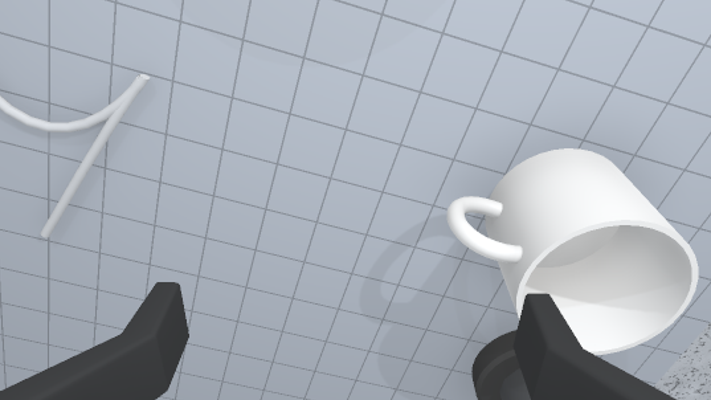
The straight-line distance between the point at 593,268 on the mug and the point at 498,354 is 0.096 metres.
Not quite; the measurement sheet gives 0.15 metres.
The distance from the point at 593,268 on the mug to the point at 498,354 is 0.15 metres.
